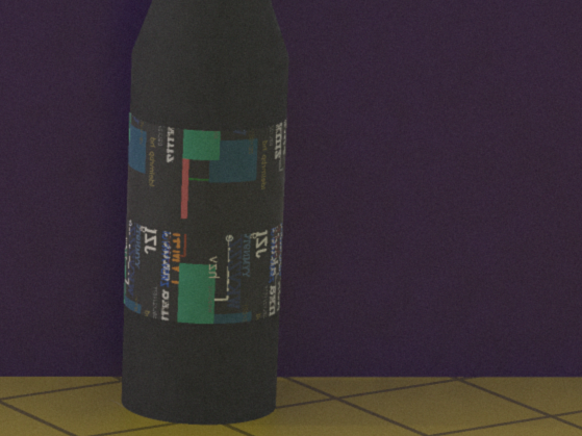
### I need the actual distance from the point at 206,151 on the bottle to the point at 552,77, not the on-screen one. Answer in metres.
~0.16 m

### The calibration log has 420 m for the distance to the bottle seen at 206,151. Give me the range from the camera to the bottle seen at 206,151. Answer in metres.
420 m can't be right. It looks like about 1.91 m.

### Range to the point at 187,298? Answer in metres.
~1.92 m

